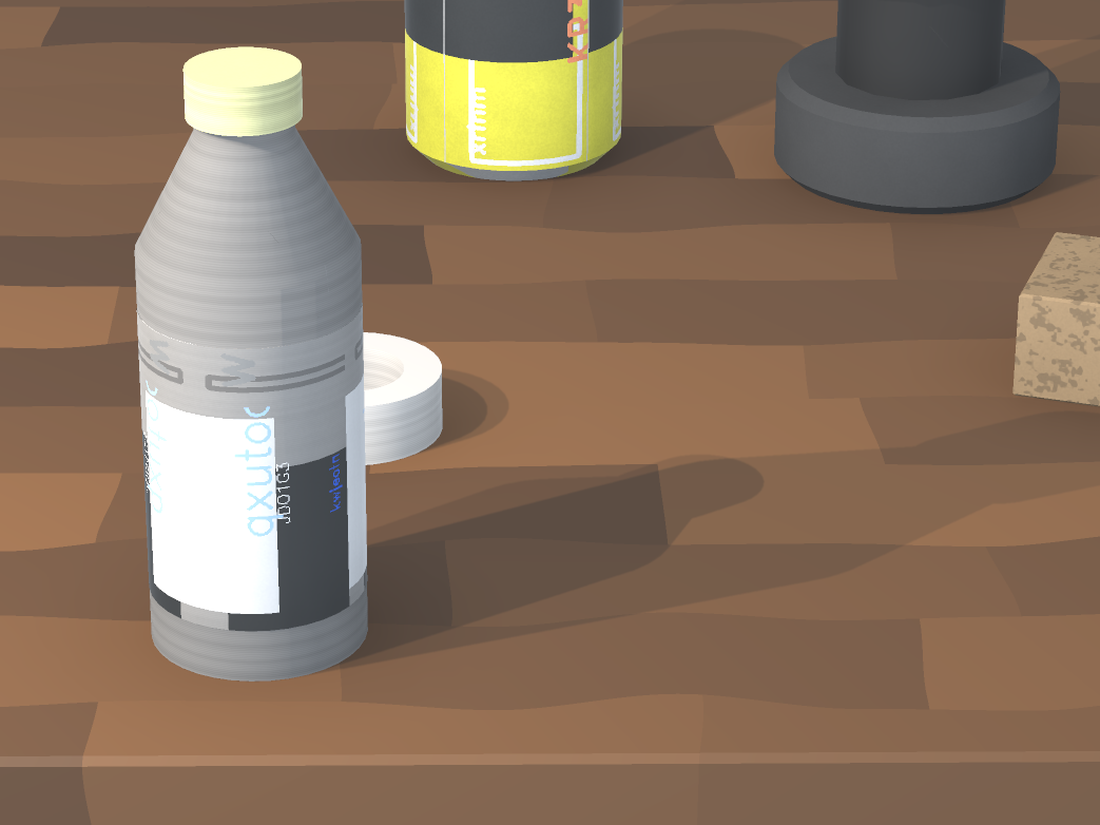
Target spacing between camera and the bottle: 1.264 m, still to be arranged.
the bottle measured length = 0.167 m.
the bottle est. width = 0.058 m.
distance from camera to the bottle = 0.98 m.
